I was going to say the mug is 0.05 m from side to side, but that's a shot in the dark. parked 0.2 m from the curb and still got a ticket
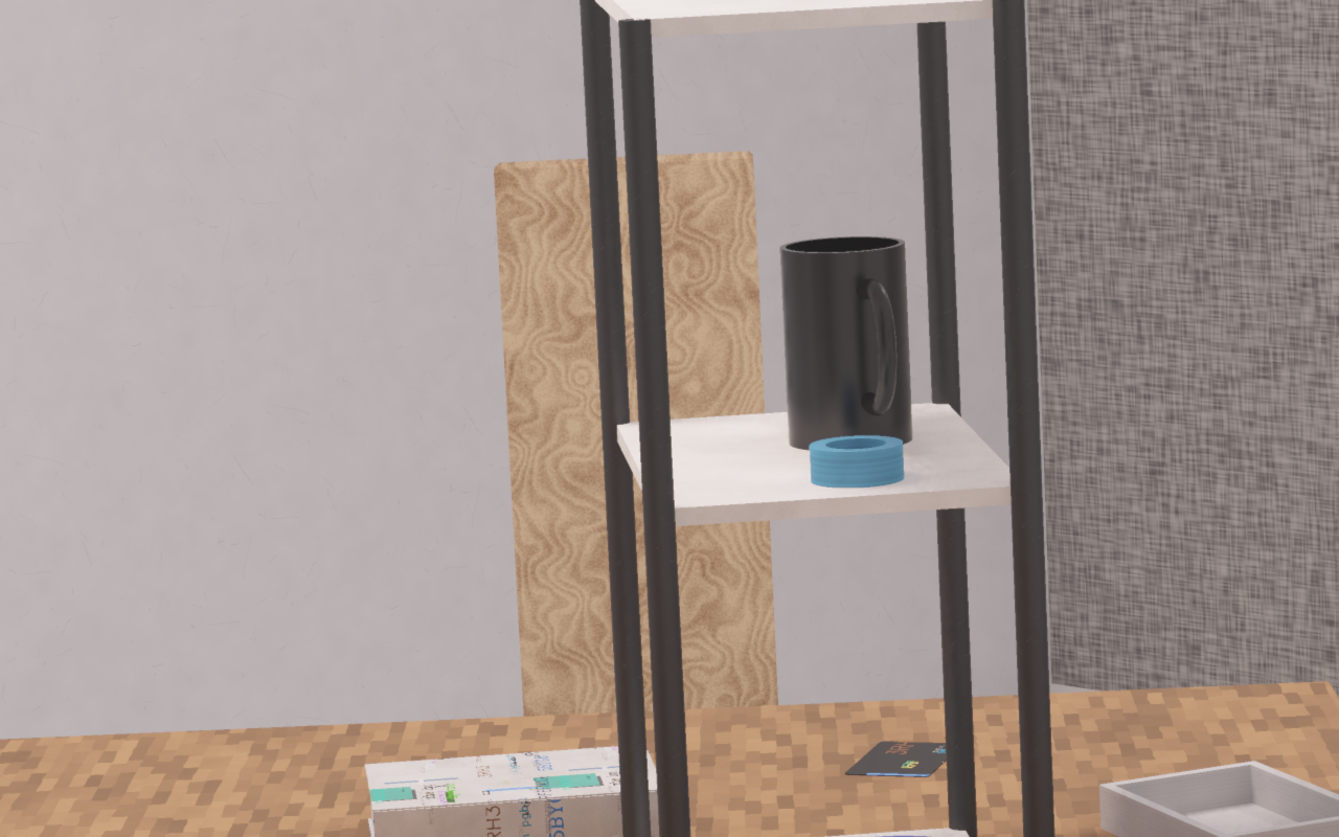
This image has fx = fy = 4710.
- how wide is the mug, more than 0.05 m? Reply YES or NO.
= YES.
